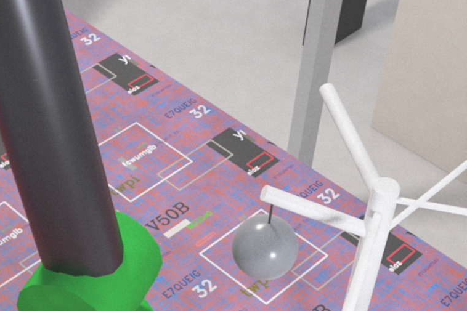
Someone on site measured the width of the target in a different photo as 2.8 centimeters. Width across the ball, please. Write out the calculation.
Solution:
Distance from the camera ≈ 87.1 cm
Edge pixels: (231, 246), (297, 246)
Size in the image = 297 - 231 = 66 px
Focal length ≈ 1040 px
Actual size = distance from the camera * size in the image / focal length = 87.1 * 66 / 1040 = 5.5 cm
